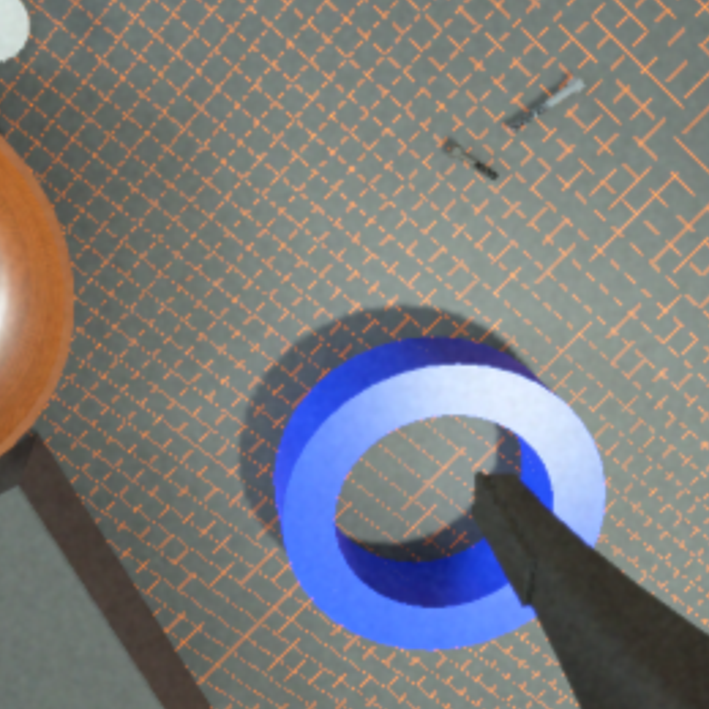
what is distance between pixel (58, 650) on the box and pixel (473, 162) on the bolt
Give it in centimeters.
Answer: Straight line: 21.6 centimetres.
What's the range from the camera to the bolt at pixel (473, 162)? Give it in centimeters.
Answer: Its depth is about 25.5 centimetres.
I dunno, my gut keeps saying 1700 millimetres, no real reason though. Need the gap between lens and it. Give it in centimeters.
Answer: Depth: 25.5 centimetres.
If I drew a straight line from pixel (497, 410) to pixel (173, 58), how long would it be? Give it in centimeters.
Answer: That's roughly 15.8 centimetres.
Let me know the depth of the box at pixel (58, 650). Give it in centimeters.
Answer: I'd say 26 centimetres.
